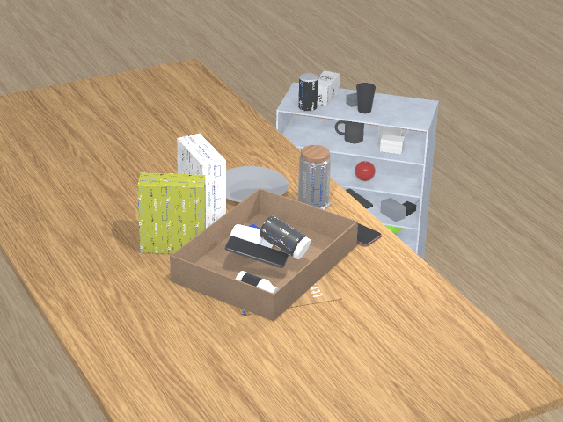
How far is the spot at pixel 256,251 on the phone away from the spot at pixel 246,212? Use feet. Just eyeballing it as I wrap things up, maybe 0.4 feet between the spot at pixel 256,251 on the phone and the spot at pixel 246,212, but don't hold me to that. Around 0.8 feet.
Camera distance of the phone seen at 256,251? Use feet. Somewhere near 10.6 feet.
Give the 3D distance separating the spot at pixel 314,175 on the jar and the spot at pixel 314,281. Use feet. Looks like 1.2 feet.
